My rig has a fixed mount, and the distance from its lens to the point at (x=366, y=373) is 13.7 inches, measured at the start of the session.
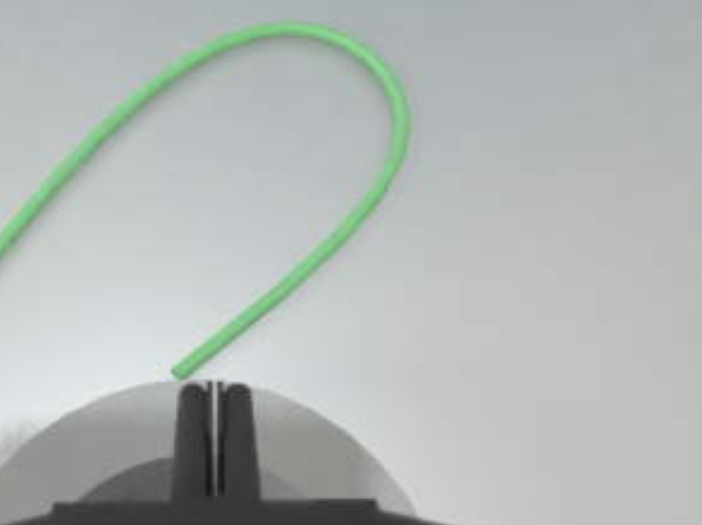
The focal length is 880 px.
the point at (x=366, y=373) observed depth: 13.7 inches
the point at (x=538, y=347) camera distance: 14.5 inches
